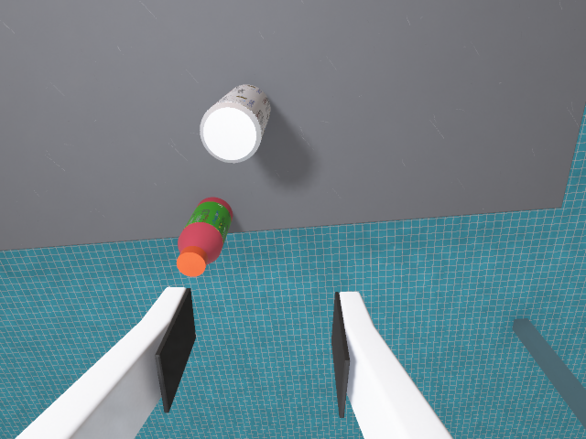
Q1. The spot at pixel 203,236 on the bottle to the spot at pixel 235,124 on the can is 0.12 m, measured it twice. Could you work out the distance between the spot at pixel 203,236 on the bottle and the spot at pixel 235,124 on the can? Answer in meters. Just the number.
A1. 0.12

